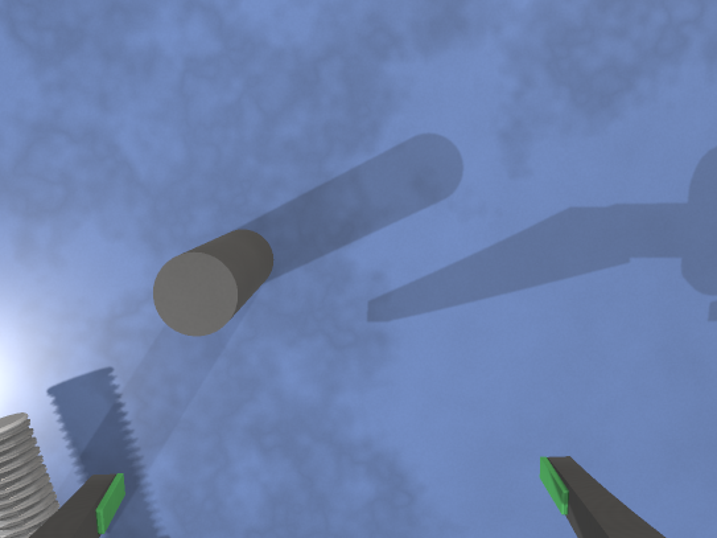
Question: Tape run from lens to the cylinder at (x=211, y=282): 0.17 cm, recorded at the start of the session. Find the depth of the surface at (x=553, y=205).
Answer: Roughly 0.236 m.

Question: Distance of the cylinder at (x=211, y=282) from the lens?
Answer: I think there's been a mix-up: it looks like 0.171 m, not 0.17 cm.

